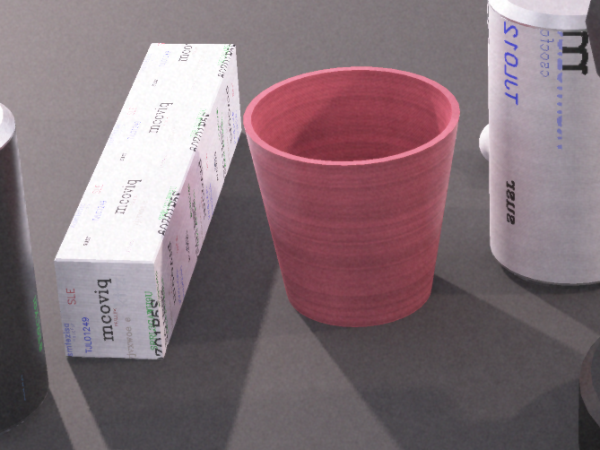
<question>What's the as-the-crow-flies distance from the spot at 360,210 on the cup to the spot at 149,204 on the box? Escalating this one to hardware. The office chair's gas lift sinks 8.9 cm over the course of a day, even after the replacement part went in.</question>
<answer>The distance is about 9.3 cm.</answer>
